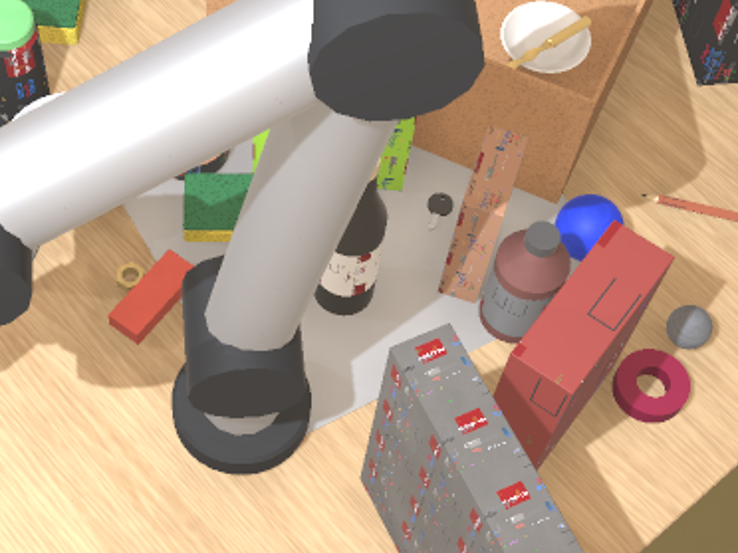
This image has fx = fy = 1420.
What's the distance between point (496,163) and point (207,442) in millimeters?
363
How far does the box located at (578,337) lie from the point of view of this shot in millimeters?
1162
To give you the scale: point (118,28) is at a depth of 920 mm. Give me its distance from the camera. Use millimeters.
920
